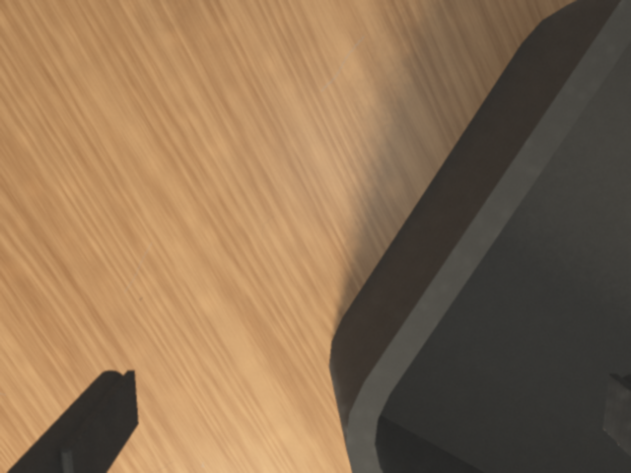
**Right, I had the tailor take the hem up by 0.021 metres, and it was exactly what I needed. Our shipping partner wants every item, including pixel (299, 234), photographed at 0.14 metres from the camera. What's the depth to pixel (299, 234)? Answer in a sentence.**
In camera coordinates, pixel (299, 234) has a depth of 0.154 metres.

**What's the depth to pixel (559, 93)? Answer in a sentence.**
Pixel (559, 93) sits 0.108 metres from the camera.

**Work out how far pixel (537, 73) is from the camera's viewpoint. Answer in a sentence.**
Seen from the camera, pixel (537, 73) lies at a depth of 0.124 metres.

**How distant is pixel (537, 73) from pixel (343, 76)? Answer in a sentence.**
Measured in 3D, the distance from pixel (343, 76) to pixel (537, 73) is 0.052 metres.

